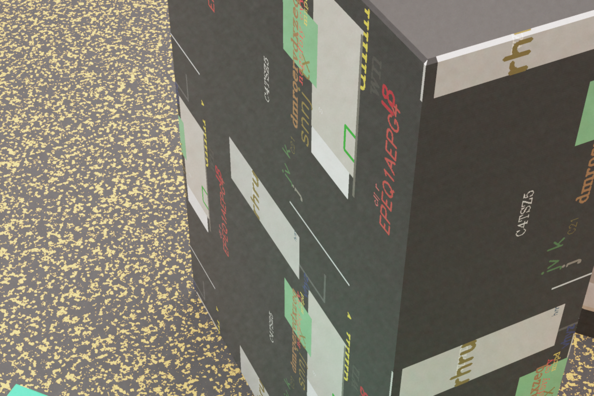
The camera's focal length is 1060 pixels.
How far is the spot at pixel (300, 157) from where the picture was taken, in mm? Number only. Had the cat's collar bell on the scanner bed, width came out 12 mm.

276

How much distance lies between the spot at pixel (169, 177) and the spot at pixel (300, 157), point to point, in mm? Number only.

226

